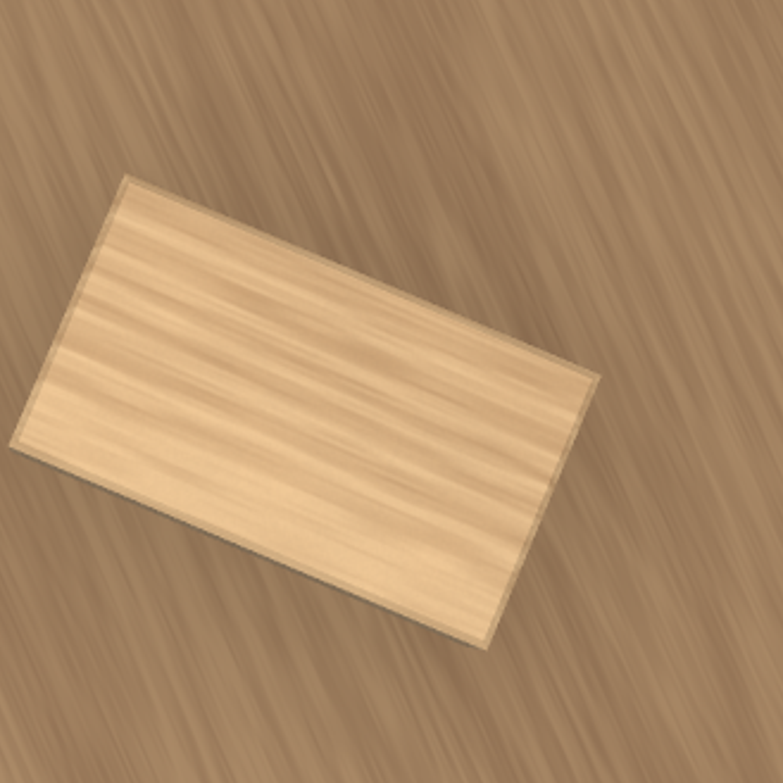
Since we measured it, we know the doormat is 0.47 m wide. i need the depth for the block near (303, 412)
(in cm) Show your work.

Actual size ≈ 9.0 cm
Endpoints: (68, 311), (540, 514)
Apparent size = √((540 - 68)² + (514 - 311)²) = 514 px
Focal length ≈ 3330 px
Distance from the camera = focal length × actual size / apparent size = 3330 × 9.0 / 514 = 58.3 cm
